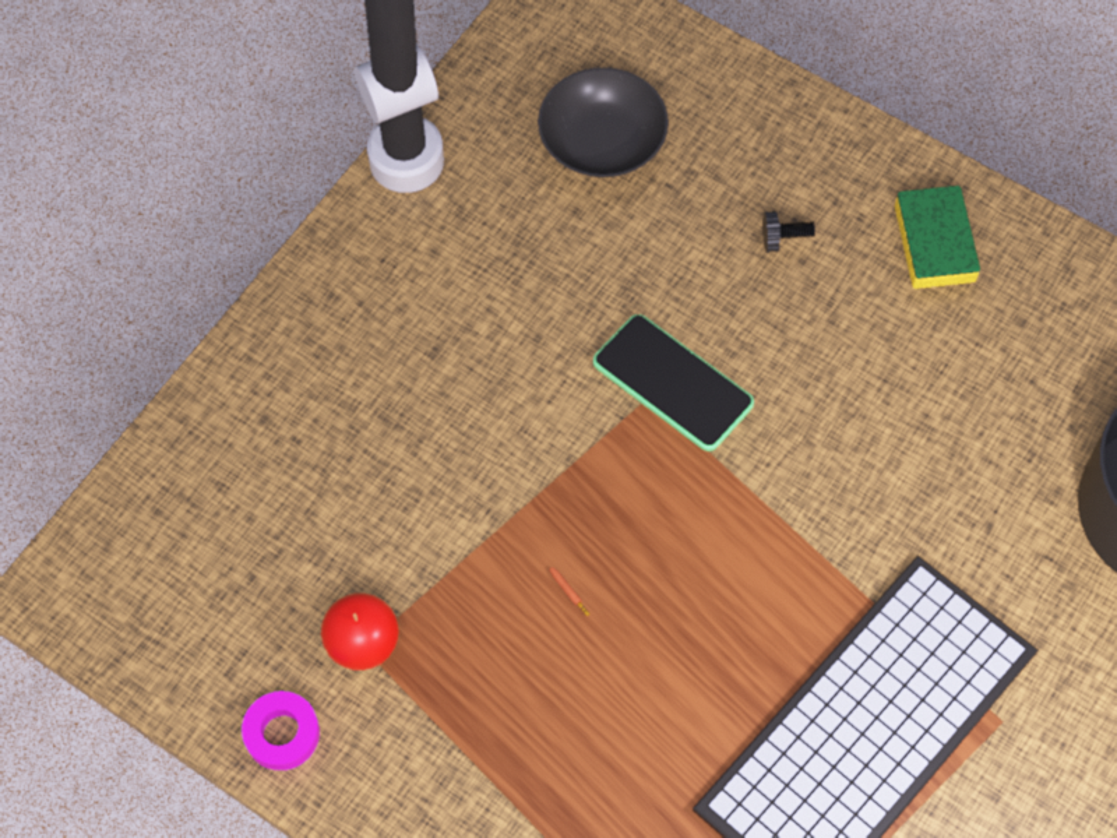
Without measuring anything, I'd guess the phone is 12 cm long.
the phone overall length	14 cm
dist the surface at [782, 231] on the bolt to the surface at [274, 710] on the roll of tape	64 cm
